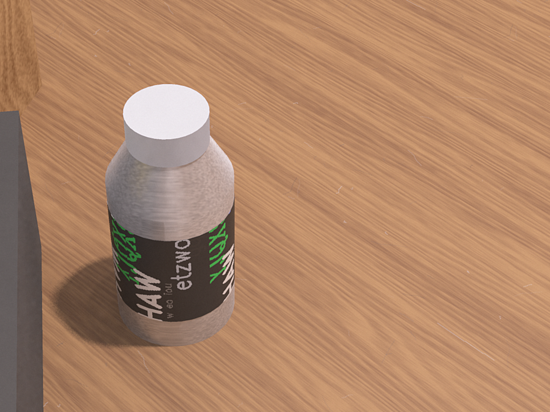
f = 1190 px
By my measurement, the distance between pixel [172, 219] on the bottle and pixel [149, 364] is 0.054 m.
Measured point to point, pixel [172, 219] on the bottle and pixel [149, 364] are 0.054 m apart.
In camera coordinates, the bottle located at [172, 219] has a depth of 0.314 m.
